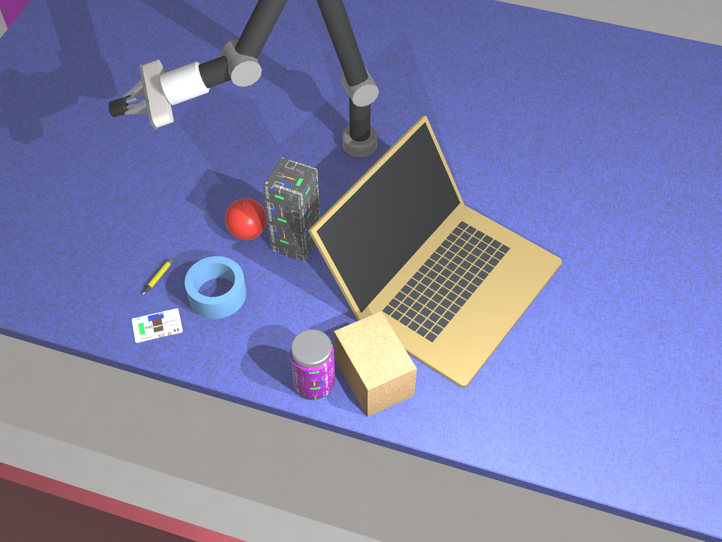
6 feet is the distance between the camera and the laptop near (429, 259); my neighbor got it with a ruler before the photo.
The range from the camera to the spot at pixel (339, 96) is 7 feet.
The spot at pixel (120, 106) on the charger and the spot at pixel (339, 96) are 2 feet apart.
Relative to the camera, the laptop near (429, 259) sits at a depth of 6 feet.
